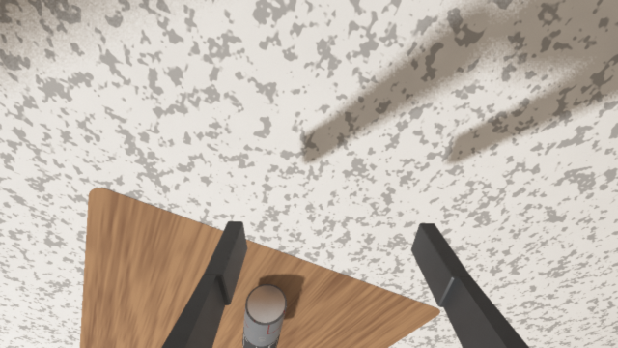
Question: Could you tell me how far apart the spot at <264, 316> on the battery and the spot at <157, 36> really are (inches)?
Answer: 7.4

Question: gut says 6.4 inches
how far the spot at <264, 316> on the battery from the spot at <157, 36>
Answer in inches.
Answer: 7.4

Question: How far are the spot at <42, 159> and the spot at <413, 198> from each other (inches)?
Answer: 9

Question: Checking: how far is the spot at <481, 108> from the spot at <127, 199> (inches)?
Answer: 8.6

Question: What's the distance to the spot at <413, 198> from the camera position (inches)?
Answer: 5.9

